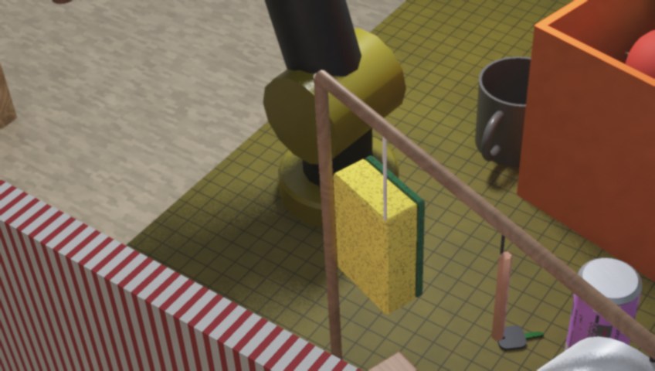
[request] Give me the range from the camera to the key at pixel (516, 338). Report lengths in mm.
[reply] 1002mm
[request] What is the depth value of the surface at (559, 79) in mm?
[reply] 1017mm
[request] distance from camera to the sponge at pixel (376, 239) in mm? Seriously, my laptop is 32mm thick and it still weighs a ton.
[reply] 734mm
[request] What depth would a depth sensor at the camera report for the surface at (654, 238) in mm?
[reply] 1023mm
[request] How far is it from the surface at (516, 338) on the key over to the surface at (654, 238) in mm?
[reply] 168mm
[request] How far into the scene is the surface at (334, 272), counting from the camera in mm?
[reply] 826mm
